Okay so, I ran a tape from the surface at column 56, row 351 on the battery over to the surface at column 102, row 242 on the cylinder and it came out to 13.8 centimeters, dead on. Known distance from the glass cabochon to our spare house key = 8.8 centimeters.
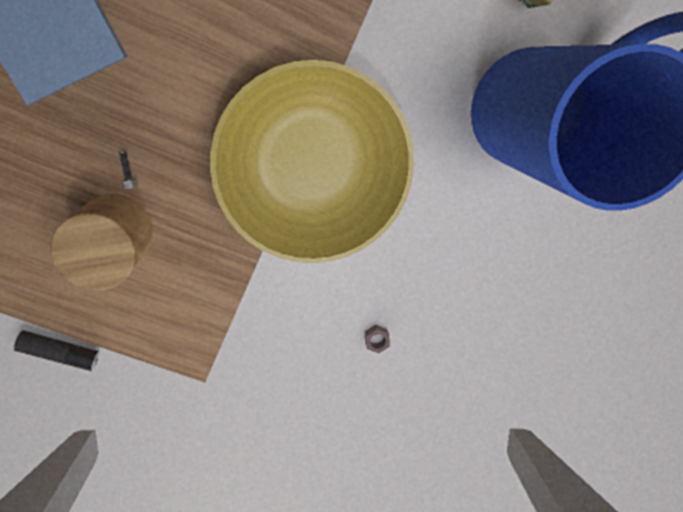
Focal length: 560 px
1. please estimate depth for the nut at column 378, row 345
50.9 centimeters
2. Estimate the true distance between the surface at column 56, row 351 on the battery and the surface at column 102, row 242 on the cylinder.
13.8 centimeters
